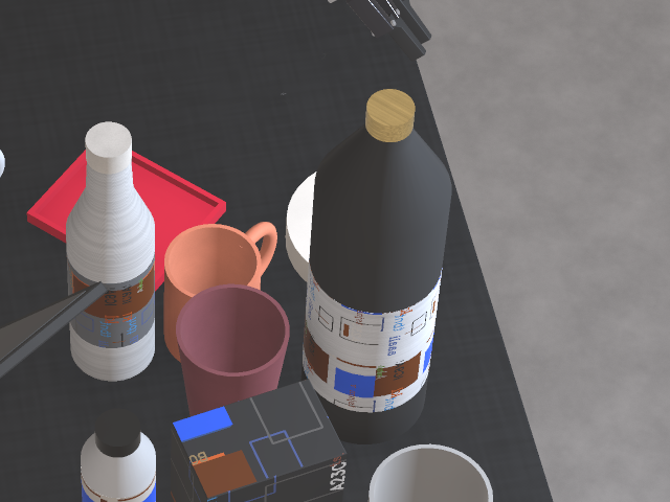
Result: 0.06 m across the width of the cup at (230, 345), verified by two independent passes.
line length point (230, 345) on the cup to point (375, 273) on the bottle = 0.14 m.
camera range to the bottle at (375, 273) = 1.46 m.
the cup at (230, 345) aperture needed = 0.06 m.
